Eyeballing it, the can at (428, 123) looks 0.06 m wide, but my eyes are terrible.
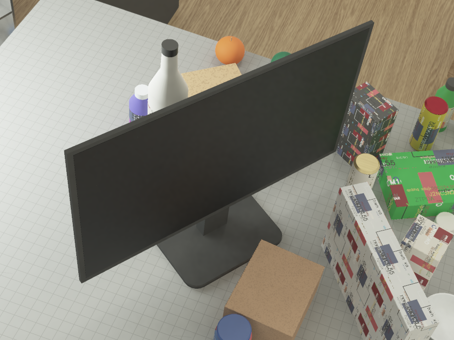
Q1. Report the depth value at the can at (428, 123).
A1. 1.71 m.

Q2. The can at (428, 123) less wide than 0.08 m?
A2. Yes.

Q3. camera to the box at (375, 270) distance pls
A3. Close to 1.36 m.

